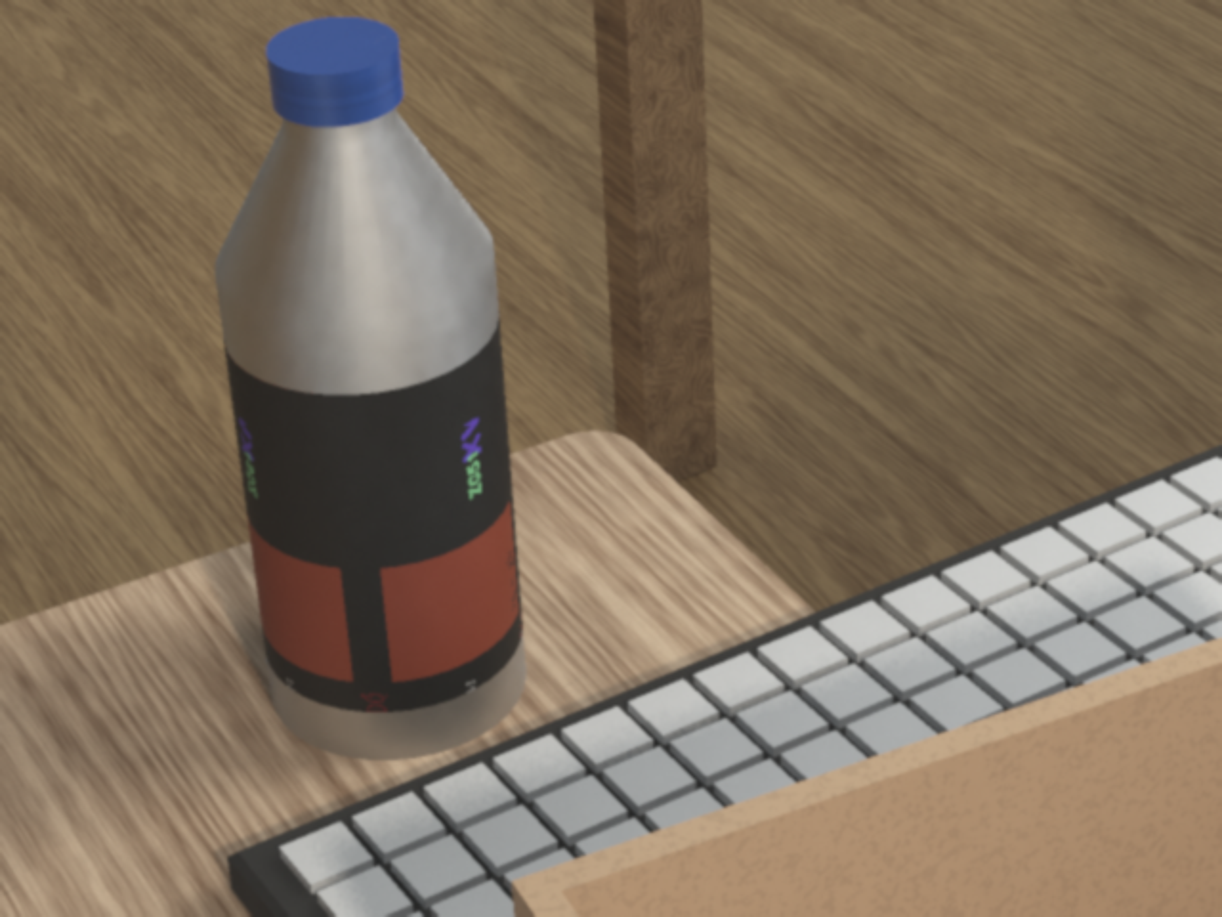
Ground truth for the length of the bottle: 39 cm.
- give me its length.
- 39 cm
